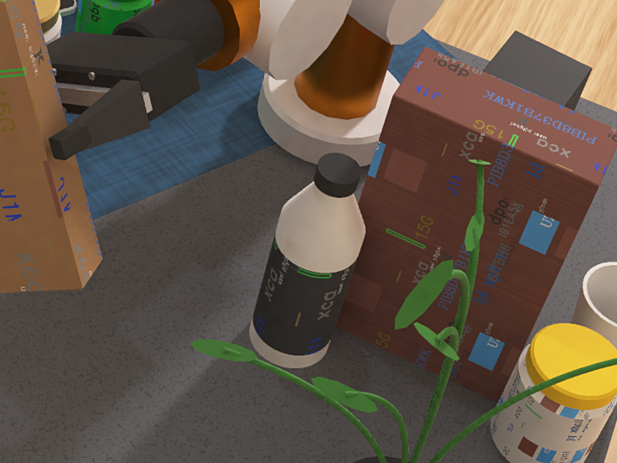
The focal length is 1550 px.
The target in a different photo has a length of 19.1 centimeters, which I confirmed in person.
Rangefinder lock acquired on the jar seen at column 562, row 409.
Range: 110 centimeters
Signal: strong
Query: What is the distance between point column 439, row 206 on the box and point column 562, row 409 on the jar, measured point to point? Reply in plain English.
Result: It comes to 16.7 centimeters.
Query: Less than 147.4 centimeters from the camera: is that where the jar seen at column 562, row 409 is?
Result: Yes
